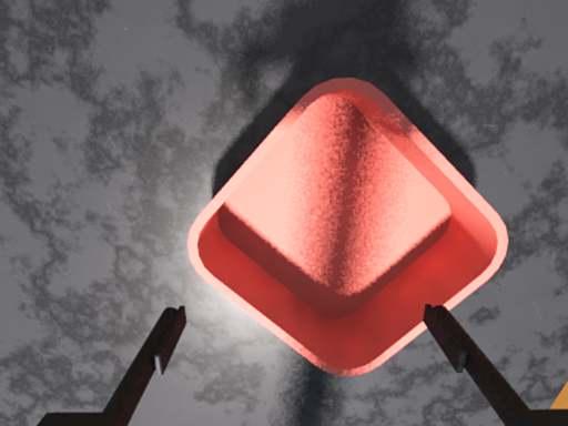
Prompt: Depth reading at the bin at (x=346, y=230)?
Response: 312 millimeters

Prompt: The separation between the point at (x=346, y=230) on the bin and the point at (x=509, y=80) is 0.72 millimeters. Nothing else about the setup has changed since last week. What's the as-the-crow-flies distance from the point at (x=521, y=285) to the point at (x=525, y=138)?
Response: 156 millimeters

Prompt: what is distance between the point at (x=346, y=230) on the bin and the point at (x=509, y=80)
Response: 0.72 millimeters can't be right. It looks like about 193 millimeters.

